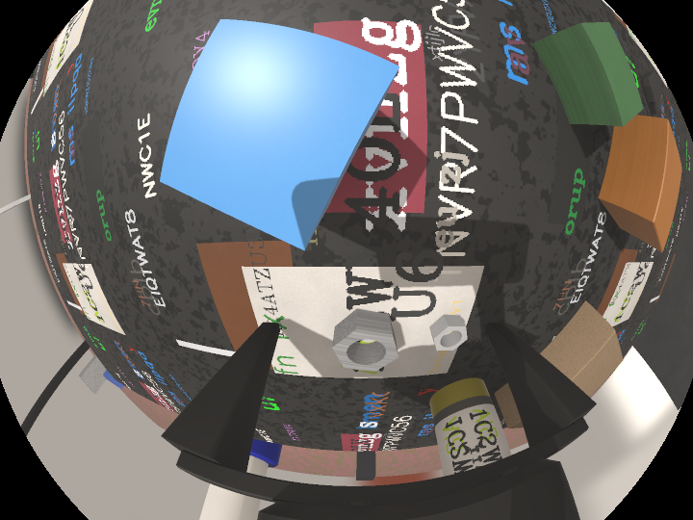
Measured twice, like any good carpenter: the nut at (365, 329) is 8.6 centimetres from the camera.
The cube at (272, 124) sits 3.4 centimetres from the camera.
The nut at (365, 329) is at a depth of 8.6 centimetres.
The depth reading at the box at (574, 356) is 8.5 centimetres.
